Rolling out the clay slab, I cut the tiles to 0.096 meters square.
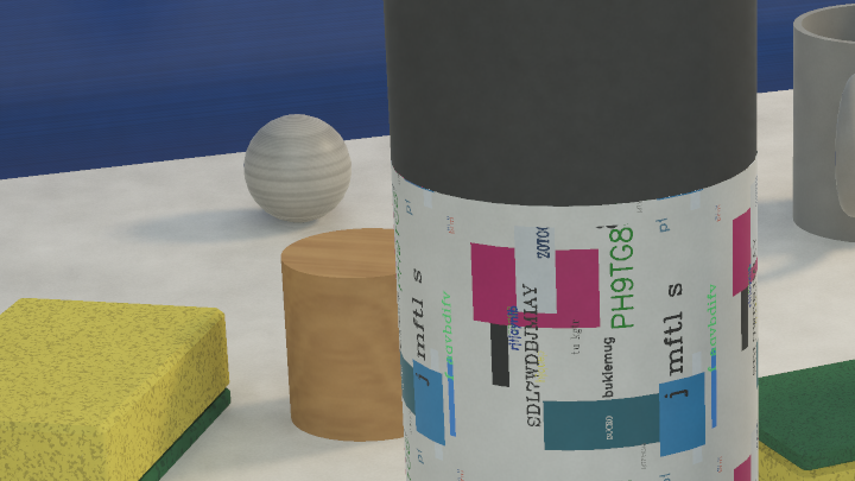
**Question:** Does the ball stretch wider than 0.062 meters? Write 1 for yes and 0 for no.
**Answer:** 0

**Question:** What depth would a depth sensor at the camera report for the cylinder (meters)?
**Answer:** Around 0.956 meters.

